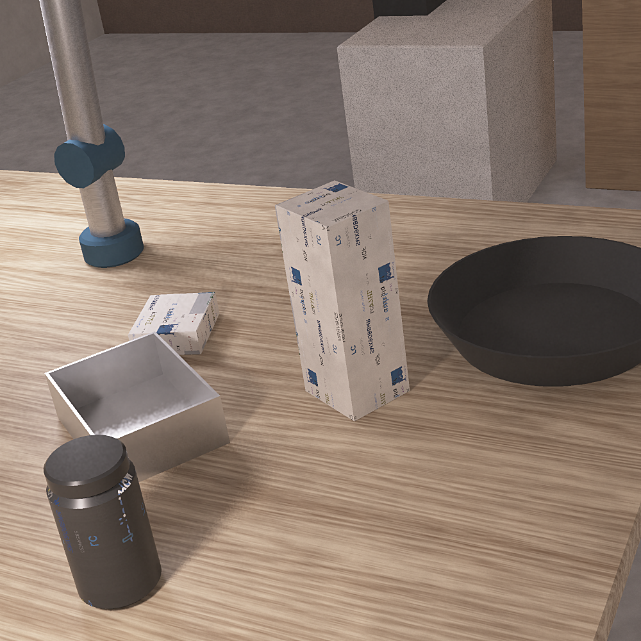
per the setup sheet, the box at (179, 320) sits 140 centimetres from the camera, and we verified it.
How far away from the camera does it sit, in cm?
140 centimetres.
